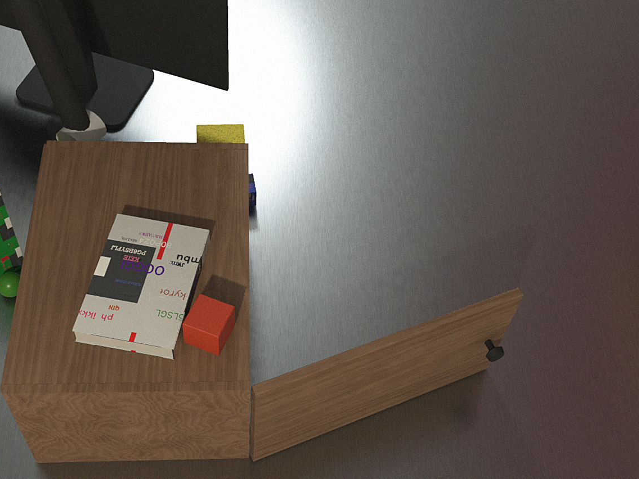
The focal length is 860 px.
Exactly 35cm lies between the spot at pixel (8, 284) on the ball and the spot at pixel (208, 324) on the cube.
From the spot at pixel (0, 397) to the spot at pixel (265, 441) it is 32cm.
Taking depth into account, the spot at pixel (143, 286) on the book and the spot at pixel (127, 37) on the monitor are 46cm apart.
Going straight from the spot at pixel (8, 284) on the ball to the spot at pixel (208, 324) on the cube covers 35cm.
